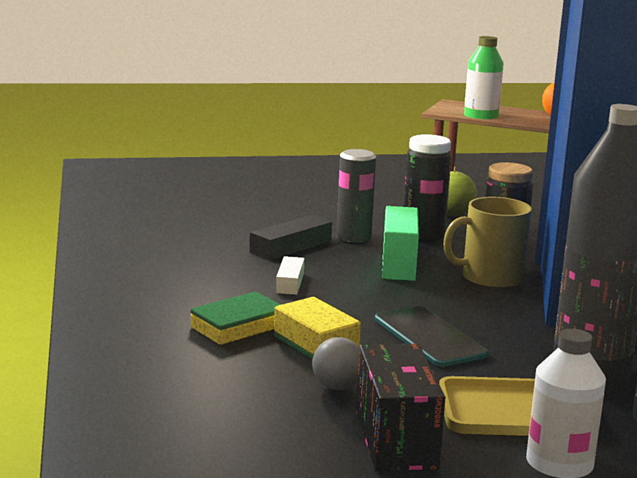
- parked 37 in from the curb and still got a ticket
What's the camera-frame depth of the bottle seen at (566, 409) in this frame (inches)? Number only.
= 40.5
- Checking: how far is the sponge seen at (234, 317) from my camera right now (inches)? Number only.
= 51.8
